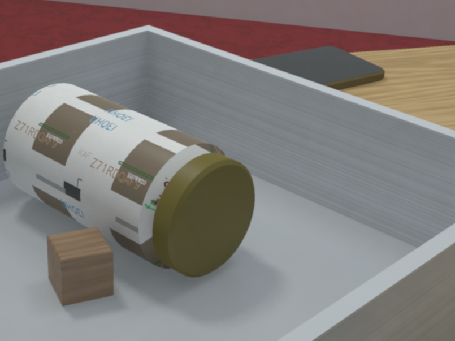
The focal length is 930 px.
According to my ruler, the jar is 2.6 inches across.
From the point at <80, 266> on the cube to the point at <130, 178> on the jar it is 1.9 inches.
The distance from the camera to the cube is 17.7 inches.
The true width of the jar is 2.6 inches.
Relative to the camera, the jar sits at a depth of 18.2 inches.
